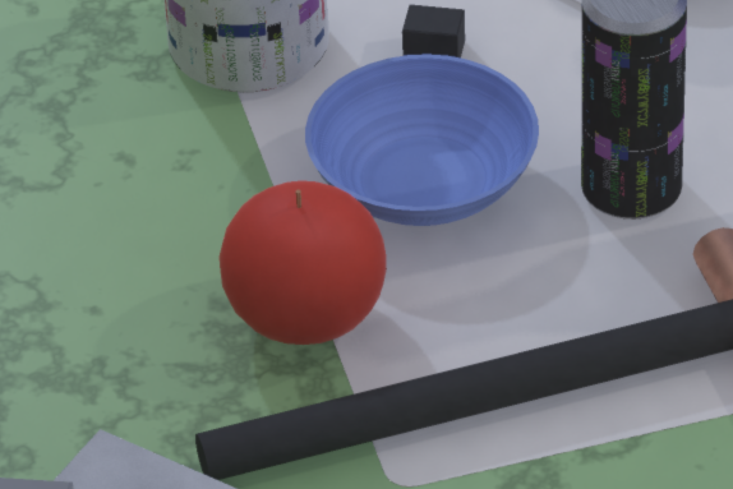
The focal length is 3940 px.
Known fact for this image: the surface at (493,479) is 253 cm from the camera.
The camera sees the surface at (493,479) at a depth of 253 cm.
